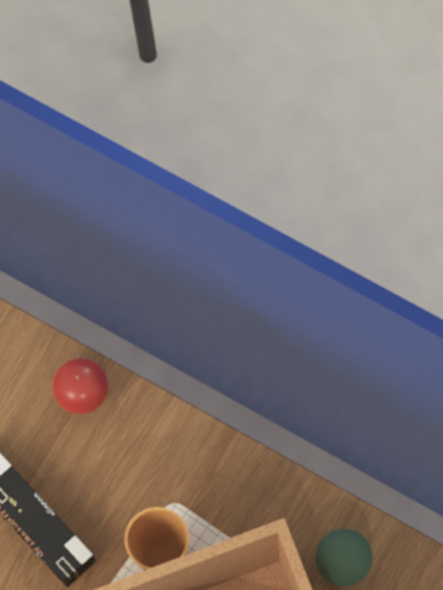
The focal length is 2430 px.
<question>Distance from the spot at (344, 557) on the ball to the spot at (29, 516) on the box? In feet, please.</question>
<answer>1.2</answer>
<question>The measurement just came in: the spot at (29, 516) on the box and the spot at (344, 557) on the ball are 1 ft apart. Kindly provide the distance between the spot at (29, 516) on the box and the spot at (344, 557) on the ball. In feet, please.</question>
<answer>1</answer>
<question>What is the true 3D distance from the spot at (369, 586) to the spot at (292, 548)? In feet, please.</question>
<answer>0.5</answer>
